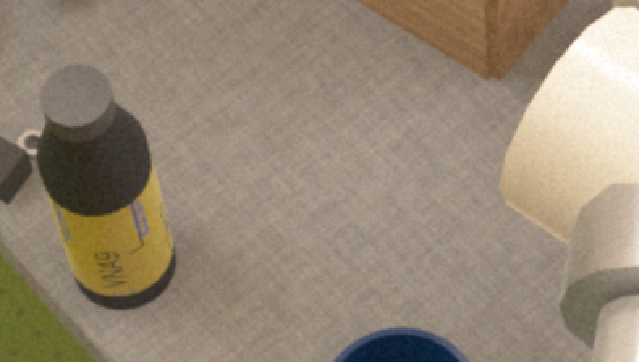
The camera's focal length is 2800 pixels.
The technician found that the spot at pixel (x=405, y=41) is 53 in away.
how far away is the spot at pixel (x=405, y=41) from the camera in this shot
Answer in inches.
It's 53 in away.

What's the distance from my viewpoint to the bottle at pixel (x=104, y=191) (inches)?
46.9 in.

